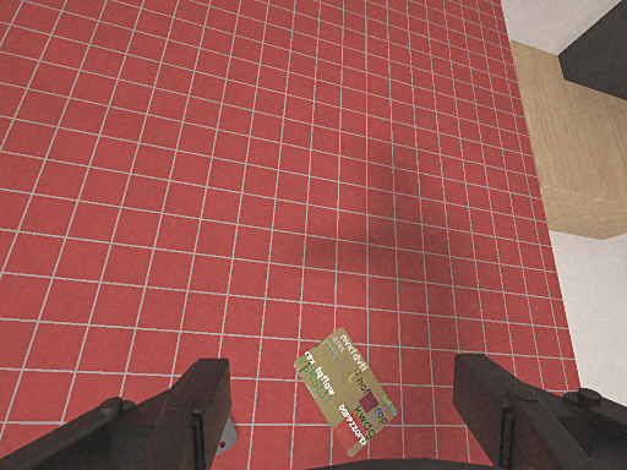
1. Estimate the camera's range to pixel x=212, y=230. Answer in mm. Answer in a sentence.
That's 297 mm.
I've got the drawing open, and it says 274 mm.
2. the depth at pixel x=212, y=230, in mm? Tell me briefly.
According to the information above, 274 mm.
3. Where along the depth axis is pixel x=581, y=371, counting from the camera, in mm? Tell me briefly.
1036 mm.
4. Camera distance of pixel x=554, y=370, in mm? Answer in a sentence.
That's 323 mm.
